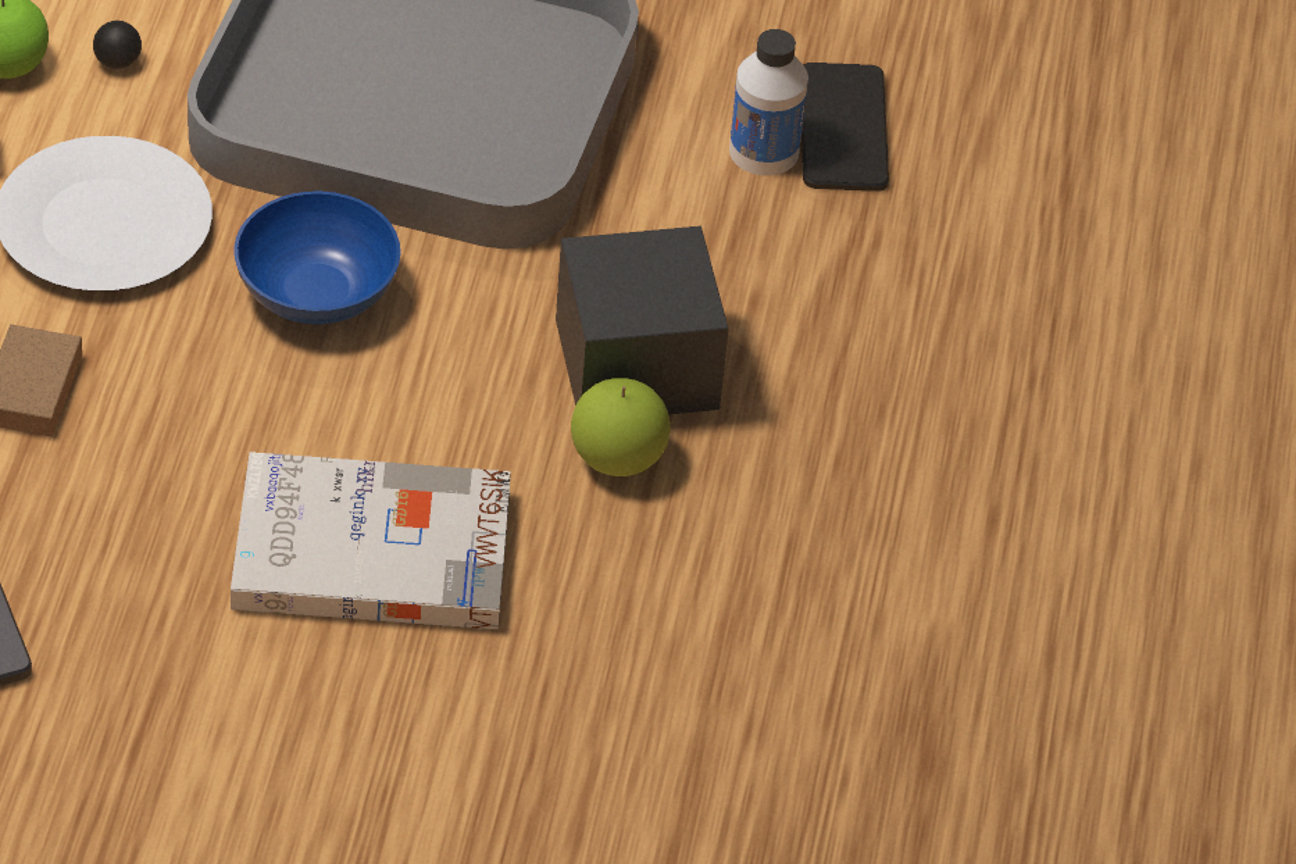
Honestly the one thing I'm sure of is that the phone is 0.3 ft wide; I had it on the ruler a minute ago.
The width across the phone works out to 0.3 ft.
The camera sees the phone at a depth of 16.2 ft.
